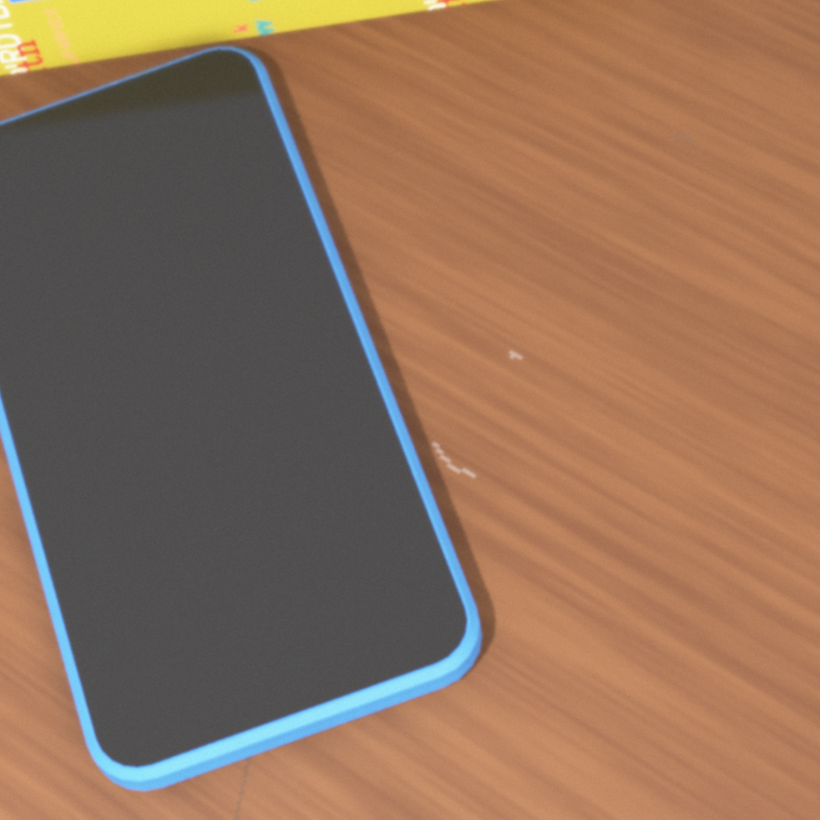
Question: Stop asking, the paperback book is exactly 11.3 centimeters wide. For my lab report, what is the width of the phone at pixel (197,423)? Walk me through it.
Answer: Distance ≈ 45.1 cm
Edges: (14, 478), (375, 350)
Span in the image = √((375 - 14)² + (478 - 350)²) = 383 px
Focal length ≈ 2310 px
Real span = distance · span in the image / focal length = 45.1 · 383 / 2310 = 7.5 cm
